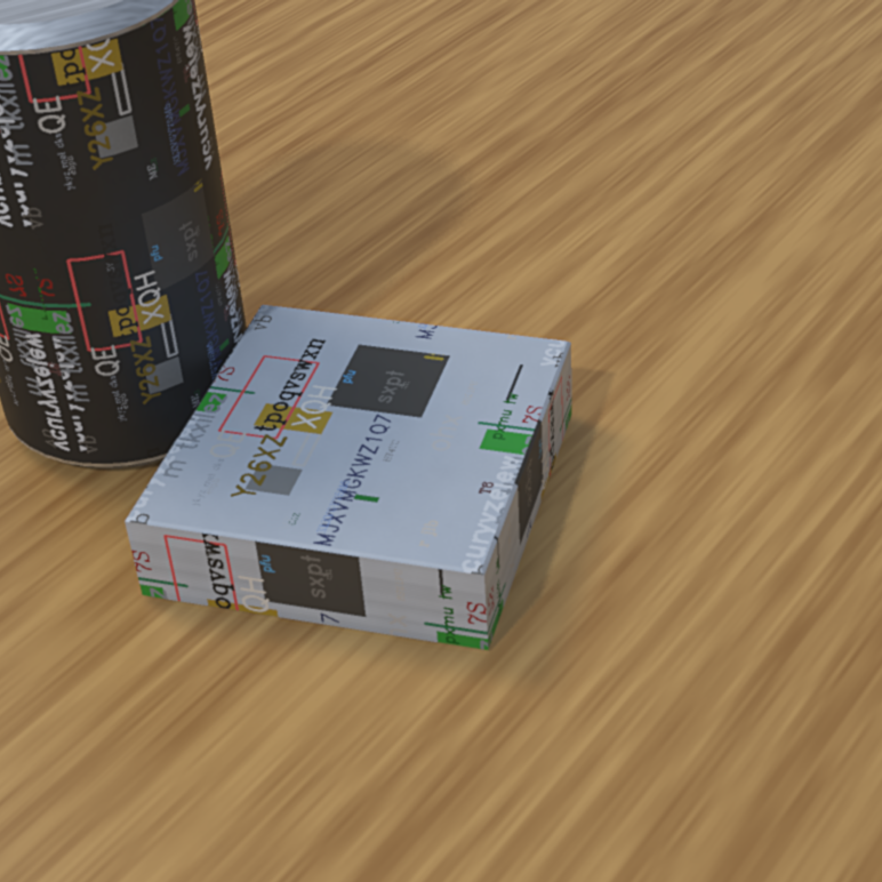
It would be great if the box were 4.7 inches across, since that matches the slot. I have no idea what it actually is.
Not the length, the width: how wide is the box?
3.5 inches

